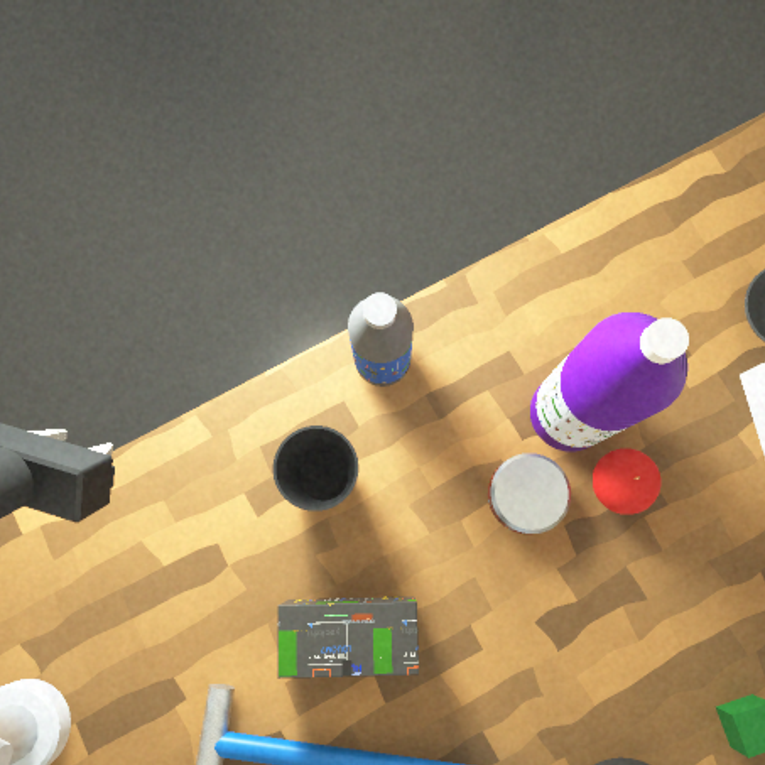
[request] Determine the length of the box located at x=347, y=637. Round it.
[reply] 5 inches.
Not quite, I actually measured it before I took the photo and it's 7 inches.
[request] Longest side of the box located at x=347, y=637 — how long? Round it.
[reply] 7 inches.
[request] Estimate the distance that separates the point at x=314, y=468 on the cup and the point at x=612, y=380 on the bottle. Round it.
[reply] Straight line: 19 inches.
